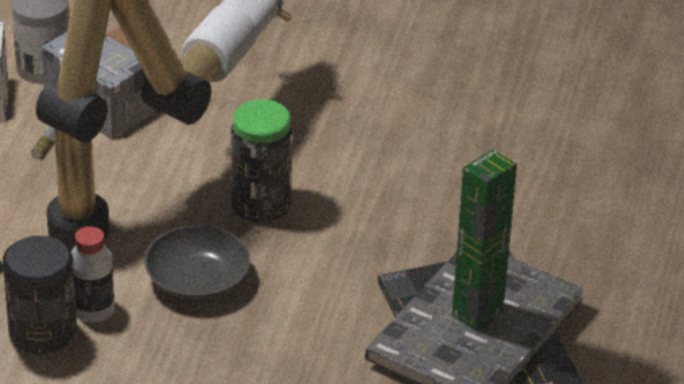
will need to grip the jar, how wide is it 0.07 metres or so.
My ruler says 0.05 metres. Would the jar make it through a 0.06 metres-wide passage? yes
